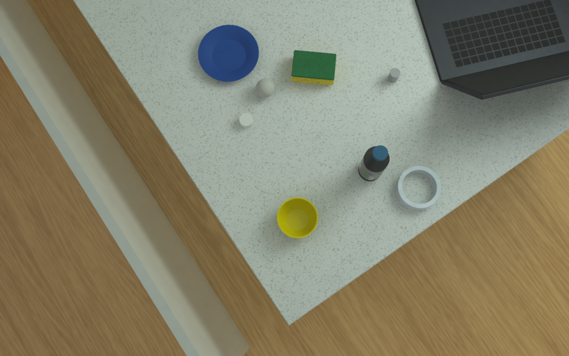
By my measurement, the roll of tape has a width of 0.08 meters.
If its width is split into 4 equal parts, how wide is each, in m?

0.02

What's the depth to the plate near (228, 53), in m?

1.12

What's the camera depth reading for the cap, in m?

1.08

